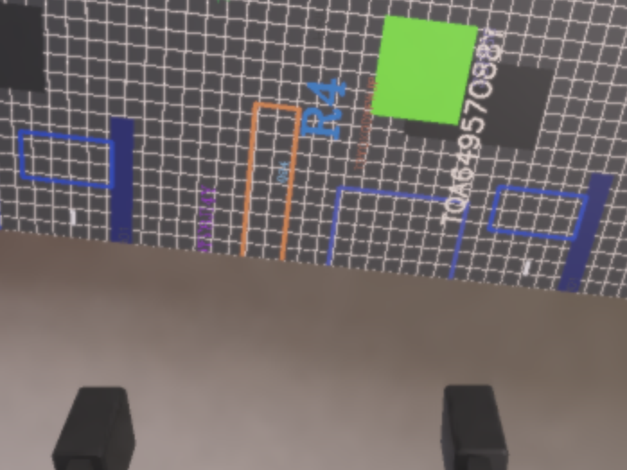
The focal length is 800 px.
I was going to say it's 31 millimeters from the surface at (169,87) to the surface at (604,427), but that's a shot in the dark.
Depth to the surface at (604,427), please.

Roughly 538 millimeters.

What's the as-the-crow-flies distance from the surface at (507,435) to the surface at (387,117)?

Roughly 229 millimeters.

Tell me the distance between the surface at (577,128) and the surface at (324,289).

Roughly 269 millimeters.

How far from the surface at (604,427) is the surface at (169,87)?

Roughly 358 millimeters.

